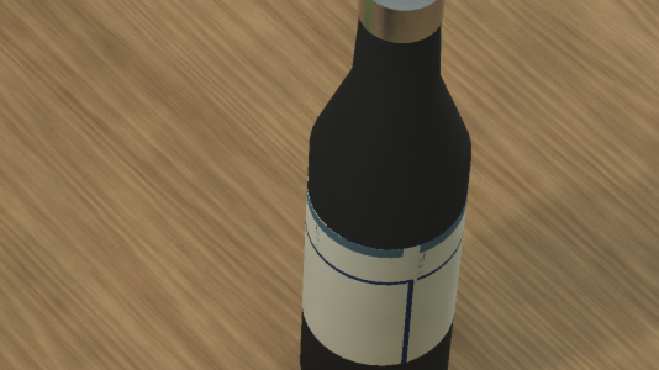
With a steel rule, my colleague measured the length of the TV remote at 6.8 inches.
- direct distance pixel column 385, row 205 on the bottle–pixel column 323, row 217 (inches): 1.3
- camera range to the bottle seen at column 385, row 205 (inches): 43.5
